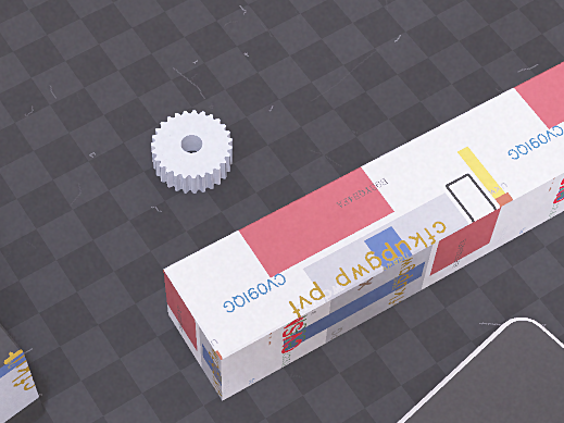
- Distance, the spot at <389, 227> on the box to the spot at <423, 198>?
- about 19 millimetres
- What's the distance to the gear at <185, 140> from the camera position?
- about 574 millimetres
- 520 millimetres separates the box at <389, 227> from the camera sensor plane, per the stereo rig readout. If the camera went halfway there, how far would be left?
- 260 millimetres
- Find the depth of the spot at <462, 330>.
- about 545 millimetres
